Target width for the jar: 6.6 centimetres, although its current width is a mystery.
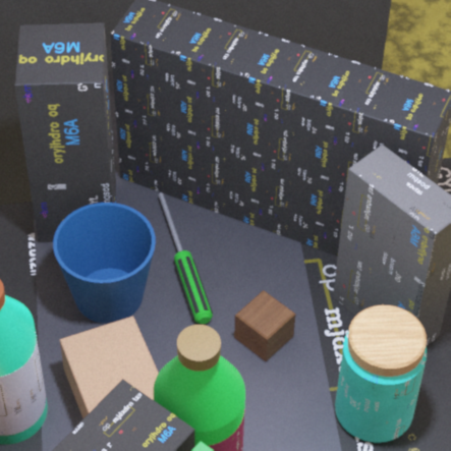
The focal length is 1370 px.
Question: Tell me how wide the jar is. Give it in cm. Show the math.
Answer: Distance ≈ 106.1 cm
Edges: (340, 365), (420, 381)
Size in the image = sqrt((420 - 340)^2 + (381 - 365)^2) = 82 px
Physical size = distance * size in the image / focal length = 106.1 * 82 / 1370 = 6.4 cm
